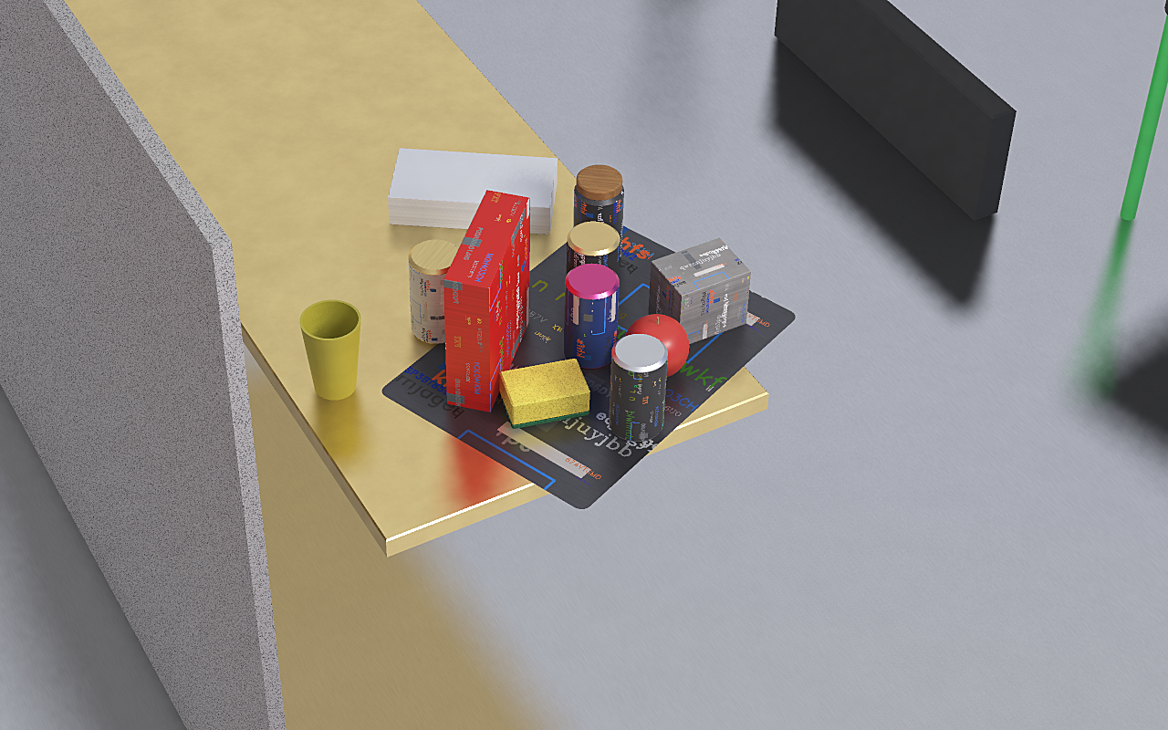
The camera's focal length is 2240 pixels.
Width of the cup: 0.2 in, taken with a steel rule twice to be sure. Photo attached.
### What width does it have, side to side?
That 0.2 in doesn't fit this picture. I'd estimate 0.2 feet.

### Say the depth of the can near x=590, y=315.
~8.9 feet

